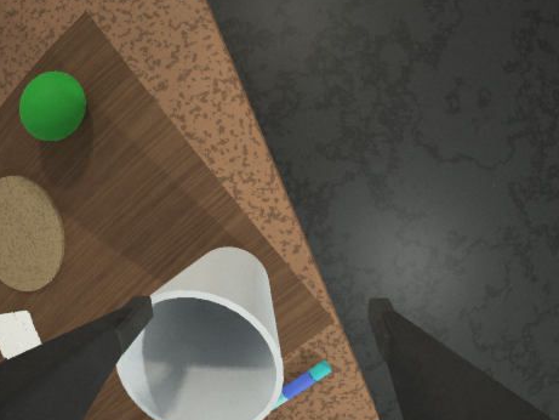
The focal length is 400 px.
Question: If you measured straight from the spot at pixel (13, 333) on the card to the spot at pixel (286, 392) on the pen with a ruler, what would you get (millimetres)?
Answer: 237

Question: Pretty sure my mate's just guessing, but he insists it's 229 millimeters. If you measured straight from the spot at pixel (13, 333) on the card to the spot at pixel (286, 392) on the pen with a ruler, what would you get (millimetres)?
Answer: 237

